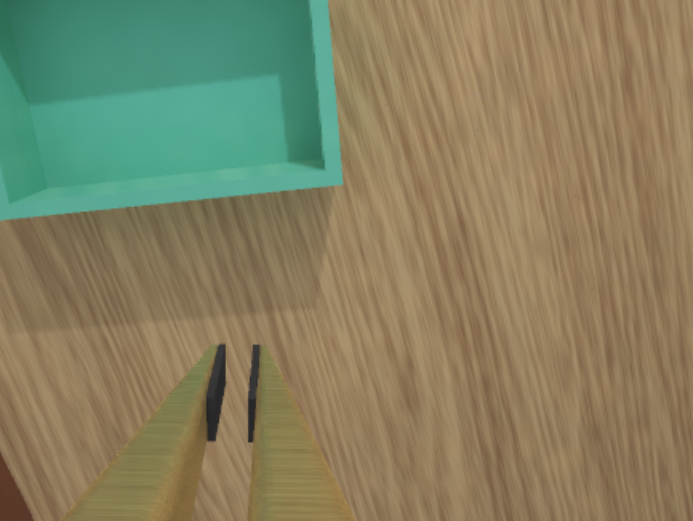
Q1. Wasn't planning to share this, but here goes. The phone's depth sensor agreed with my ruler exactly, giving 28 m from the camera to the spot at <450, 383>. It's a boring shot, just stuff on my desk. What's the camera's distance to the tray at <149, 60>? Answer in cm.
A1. 21.4 centimetres

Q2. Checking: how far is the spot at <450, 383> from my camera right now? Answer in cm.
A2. Roughly 27.6 centimetres. The 28 m figure must have the wrong number or unit.

